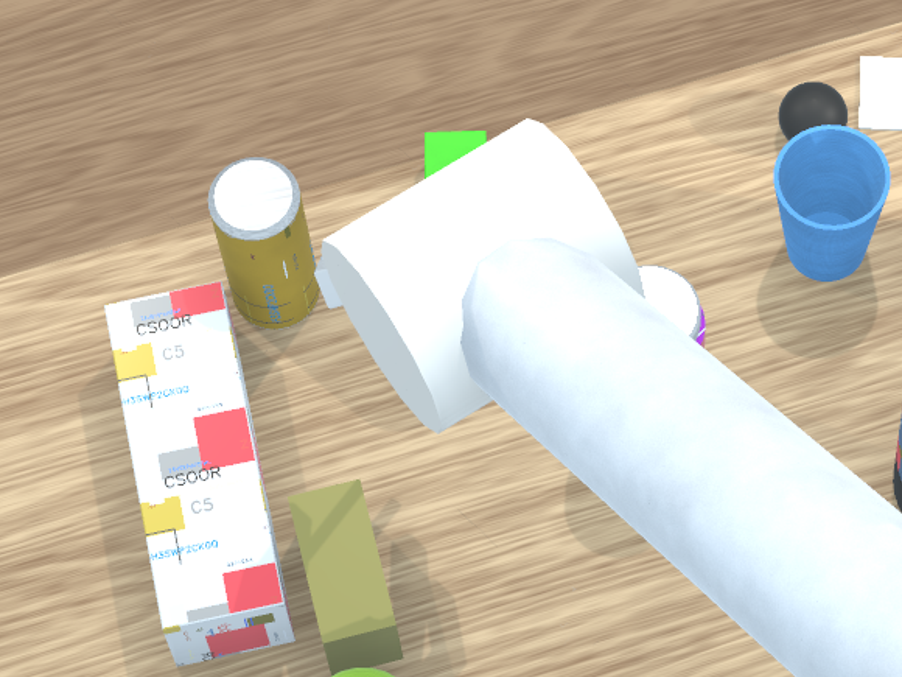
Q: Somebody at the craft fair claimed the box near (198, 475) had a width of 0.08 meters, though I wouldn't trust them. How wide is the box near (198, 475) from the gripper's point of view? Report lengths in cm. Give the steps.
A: Distance ≈ 210.5 cm
Edge pixels: (137, 485), (259, 461)
Apparent span = √((259 − 137)² + (485 − 461)²) = 124 px
Focal length ≈ 3670 px
Real span = distance × apparent span ÷ focal length = 210.5 × 124 ÷ 3670 = 7.1 cm
